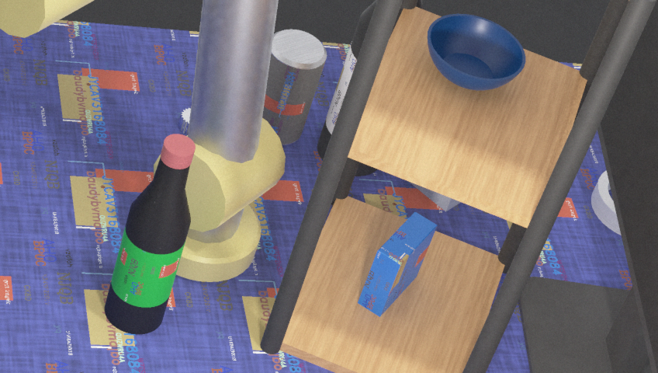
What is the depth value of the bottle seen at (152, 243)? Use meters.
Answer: In camera coordinates, the bottle seen at (152, 243) has a depth of 1.89 meters.
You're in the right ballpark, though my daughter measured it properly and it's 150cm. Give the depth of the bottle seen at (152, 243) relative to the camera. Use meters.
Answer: Relative to the camera, the bottle seen at (152, 243) sits at a depth of 1.5 meters.
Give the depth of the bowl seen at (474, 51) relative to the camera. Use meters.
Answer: Seen from the camera, the bowl seen at (474, 51) lies at a depth of 1.56 meters.
